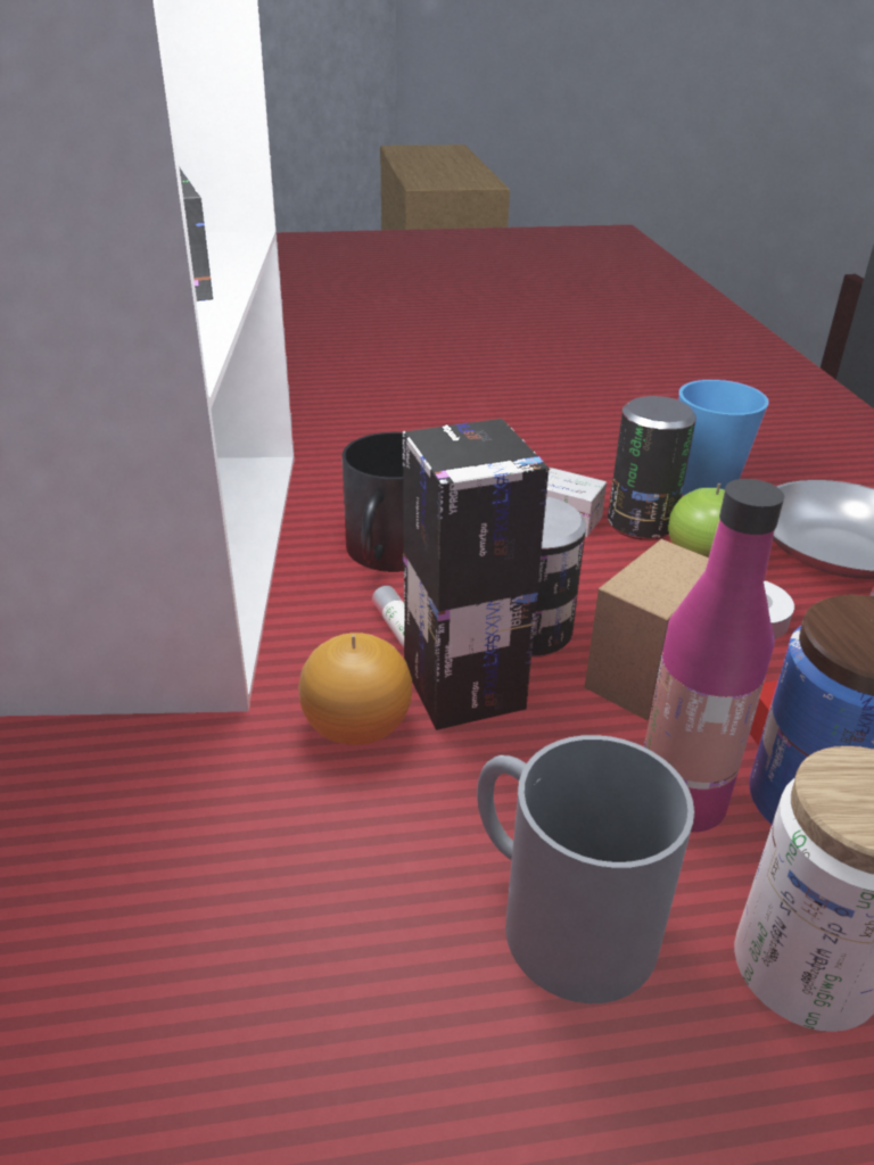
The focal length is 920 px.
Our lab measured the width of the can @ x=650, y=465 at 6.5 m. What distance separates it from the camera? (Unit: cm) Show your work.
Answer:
6.5 m can't be right, so I'll go by the picture.
Actual size ≈ 6.5 cm
Edges: (615, 461), (686, 474)
Size in the image = √((686 − 615)² + (474 − 461)²) = 72 px
Distance from the camera = focal length × actual size / size in the image = 920 × 6.5 / 72 = 83.1 cm
